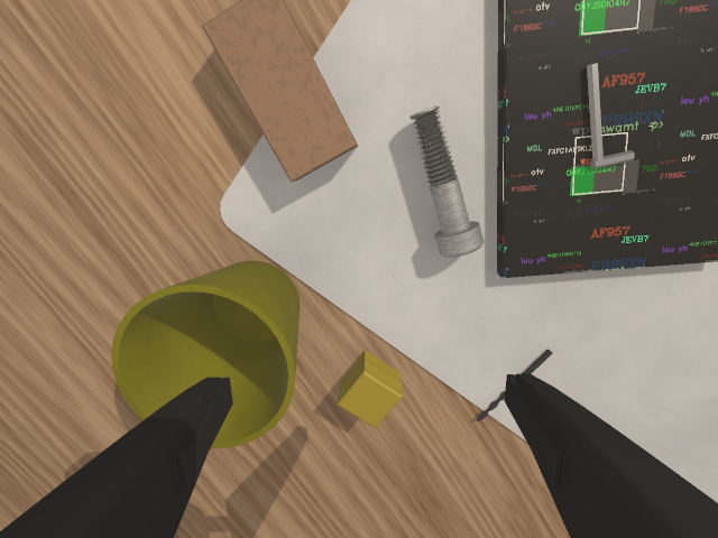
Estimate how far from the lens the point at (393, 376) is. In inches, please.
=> 9.8 inches.
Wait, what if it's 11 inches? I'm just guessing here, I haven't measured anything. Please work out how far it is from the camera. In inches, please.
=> 9.8 inches.
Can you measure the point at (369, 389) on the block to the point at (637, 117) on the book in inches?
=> 7.9 inches.
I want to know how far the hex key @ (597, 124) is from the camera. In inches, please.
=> 7.8 inches.
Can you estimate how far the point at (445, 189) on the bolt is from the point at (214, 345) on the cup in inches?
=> 6.2 inches.
